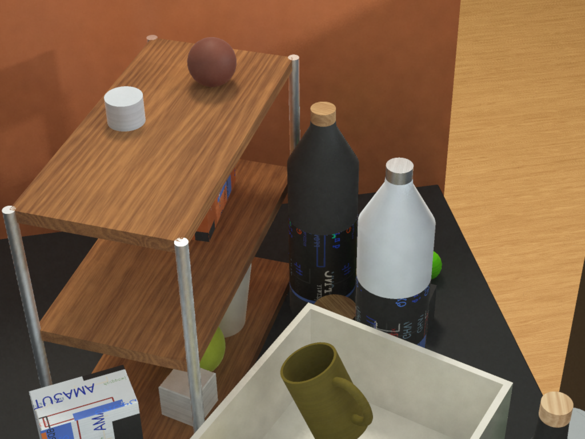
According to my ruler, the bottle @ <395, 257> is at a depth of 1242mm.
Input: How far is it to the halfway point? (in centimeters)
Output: 62.1 centimeters
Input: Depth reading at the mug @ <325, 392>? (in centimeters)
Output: 117.2 centimeters
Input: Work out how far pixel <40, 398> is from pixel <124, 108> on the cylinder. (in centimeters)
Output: 31.9 centimeters
